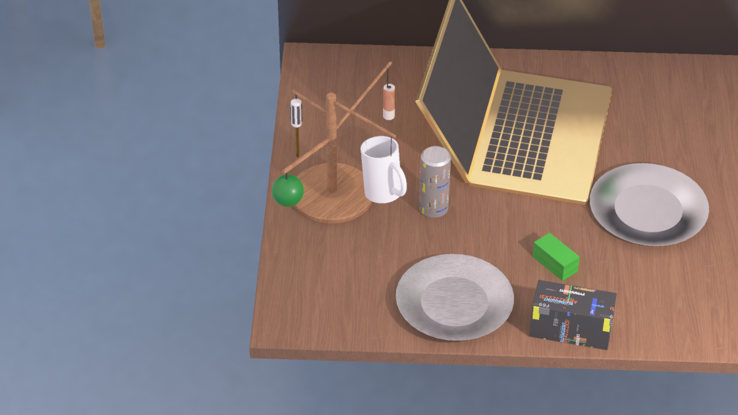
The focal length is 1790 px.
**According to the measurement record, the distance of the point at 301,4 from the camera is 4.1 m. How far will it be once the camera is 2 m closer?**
2.1 m.

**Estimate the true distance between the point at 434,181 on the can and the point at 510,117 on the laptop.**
Roughly 0.37 m.

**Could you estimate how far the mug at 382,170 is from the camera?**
Roughly 3.6 m.

